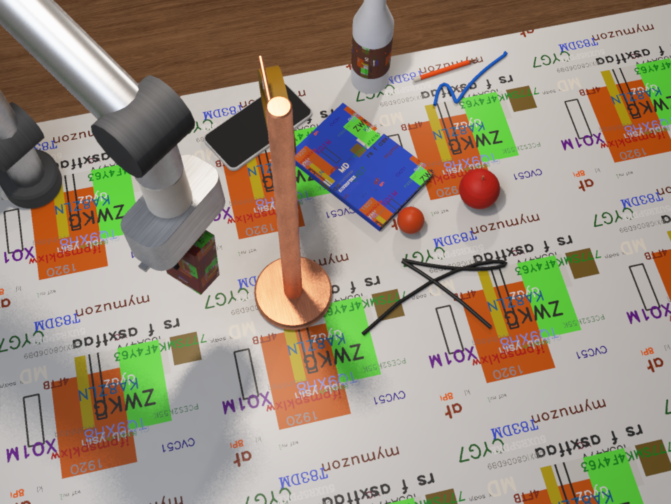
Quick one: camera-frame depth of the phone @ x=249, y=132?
Approximately 59.6in.
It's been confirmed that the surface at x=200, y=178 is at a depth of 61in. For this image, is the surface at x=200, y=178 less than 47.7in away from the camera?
nope
